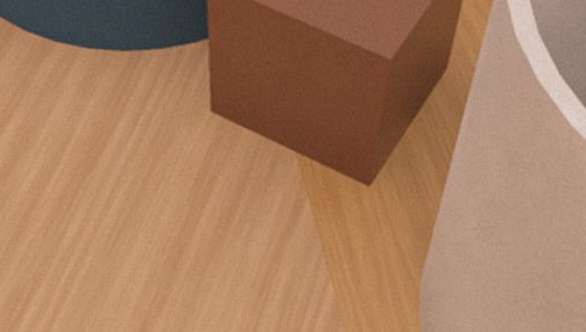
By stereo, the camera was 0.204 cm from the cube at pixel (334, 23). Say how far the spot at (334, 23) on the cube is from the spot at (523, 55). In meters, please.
0.071 m.

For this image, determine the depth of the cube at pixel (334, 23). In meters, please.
About 0.204 m, going by the photo. Is 0.204 cm a typo?

